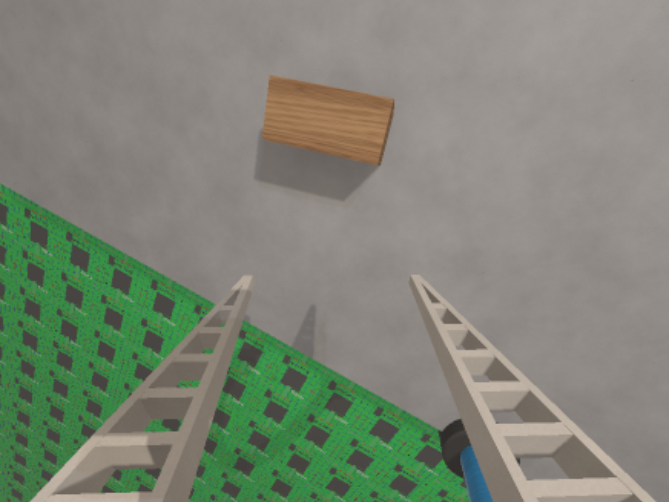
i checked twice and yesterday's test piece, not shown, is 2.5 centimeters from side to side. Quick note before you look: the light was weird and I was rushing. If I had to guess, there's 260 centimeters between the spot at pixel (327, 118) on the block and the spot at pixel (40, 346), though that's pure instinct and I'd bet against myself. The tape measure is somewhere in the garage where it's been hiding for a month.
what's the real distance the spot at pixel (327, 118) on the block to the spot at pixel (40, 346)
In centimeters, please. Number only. 204.4
